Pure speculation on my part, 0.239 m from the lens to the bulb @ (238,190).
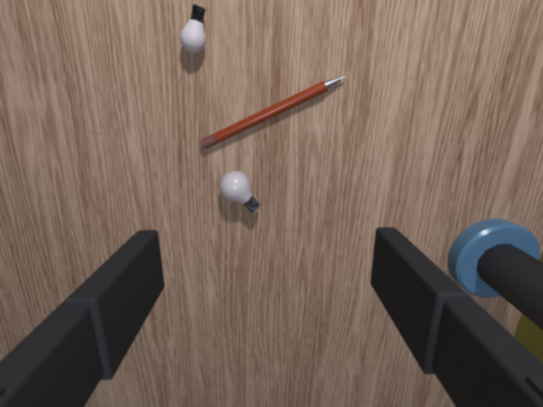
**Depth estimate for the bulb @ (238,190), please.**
0.29 m

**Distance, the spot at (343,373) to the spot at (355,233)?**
0.201 m

